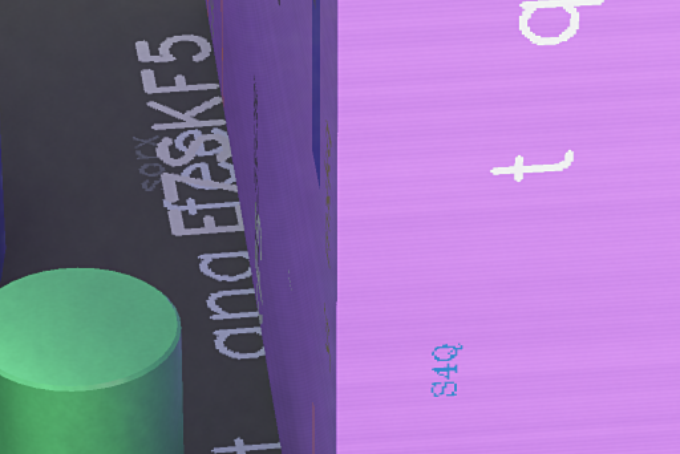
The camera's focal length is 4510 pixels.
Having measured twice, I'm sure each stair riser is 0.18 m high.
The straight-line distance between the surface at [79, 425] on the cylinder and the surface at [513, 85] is 0.1 m.
